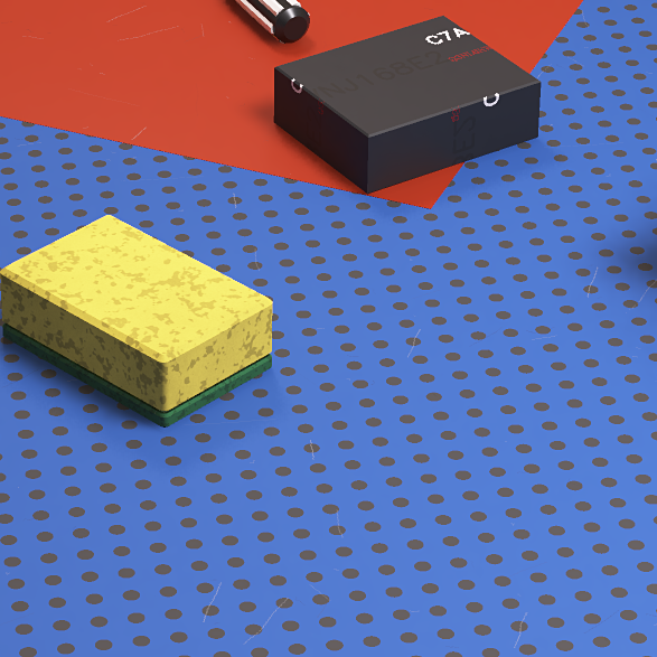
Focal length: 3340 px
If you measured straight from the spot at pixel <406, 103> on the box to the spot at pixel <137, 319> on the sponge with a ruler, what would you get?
approx. 20 cm

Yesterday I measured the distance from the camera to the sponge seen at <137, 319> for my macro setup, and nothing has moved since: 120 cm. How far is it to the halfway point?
60 cm

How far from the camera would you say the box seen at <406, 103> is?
approx. 134 cm

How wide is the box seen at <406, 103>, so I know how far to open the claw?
approx. 10 cm

